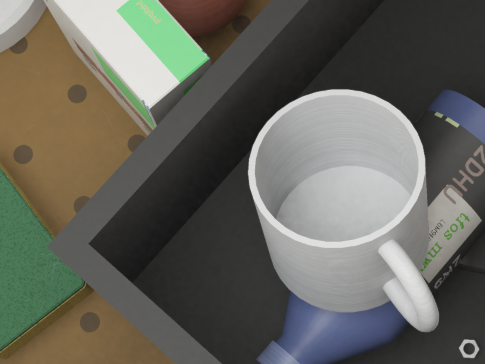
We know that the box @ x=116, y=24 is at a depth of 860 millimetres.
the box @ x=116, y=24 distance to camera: 860 millimetres
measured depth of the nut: 1008 millimetres
